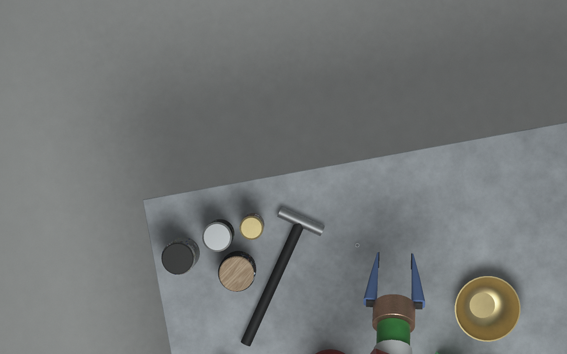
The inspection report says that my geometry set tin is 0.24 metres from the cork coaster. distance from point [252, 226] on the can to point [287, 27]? Around 1.21 metres.
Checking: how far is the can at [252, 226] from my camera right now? Maybe 2 metres.
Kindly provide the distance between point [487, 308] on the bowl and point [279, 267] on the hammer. Looks like 0.5 metres.
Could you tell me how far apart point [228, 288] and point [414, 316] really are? Somewhere around 0.45 metres.
